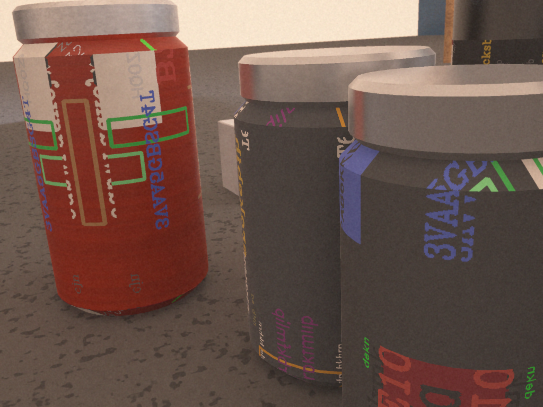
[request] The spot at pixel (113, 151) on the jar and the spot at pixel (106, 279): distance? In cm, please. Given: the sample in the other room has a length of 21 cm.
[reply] approximately 5.8 cm
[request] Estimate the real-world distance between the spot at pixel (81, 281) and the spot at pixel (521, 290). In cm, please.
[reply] approximately 18.8 cm
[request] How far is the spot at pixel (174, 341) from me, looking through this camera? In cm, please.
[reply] approximately 22.6 cm
